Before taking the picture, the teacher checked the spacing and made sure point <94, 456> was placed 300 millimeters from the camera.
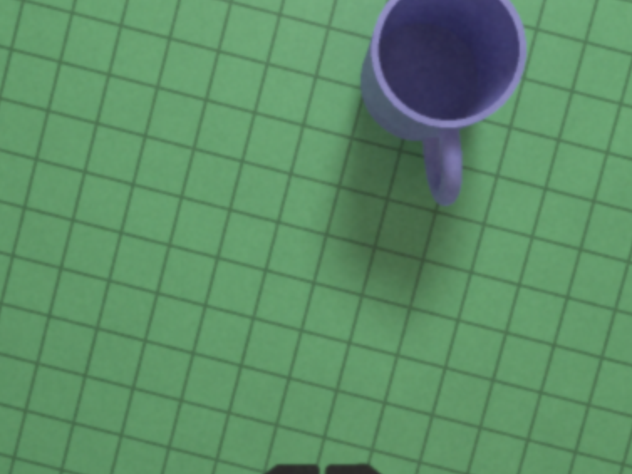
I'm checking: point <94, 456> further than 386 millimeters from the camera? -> No
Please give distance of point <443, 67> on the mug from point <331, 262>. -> 92 millimeters
